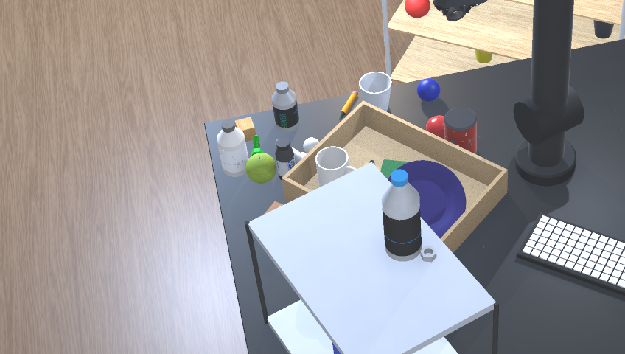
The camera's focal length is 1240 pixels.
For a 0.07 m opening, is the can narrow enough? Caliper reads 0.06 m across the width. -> yes
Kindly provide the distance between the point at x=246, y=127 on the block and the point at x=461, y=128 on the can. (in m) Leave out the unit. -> 0.44
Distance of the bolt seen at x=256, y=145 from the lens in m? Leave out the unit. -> 2.47
